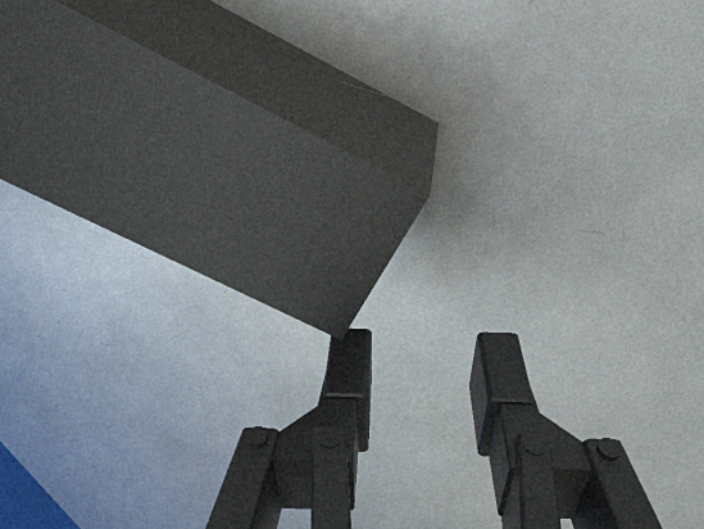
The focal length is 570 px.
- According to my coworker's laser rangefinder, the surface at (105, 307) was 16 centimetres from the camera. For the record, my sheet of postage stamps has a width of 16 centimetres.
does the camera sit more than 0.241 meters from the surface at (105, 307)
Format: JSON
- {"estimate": false}
